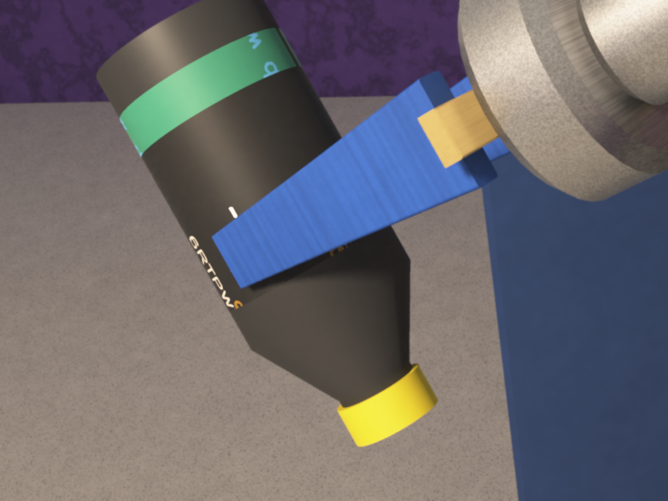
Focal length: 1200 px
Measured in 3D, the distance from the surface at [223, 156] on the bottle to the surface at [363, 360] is 75 mm.
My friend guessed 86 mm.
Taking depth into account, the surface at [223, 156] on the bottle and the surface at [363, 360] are 75 mm apart.
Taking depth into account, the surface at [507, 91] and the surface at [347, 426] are 137 mm apart.
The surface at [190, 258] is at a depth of 2787 mm.
